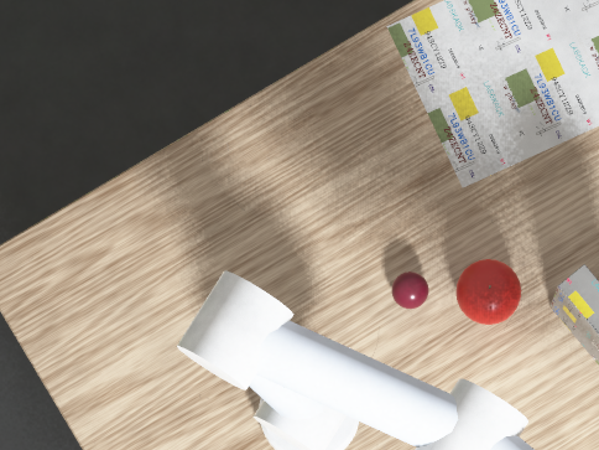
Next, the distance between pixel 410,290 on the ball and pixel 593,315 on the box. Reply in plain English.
The distance is about 0.24m.
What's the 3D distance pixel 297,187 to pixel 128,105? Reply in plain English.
Somewhere around 0.85m.
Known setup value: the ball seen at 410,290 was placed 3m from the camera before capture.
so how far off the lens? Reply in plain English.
3m.
